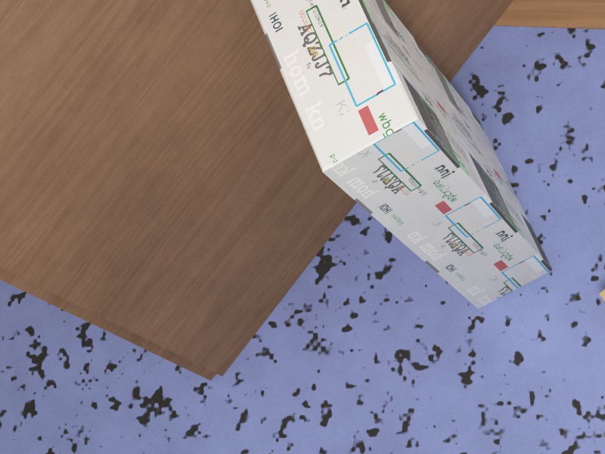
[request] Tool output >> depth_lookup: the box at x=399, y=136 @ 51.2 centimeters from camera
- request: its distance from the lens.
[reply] 51.2 centimeters
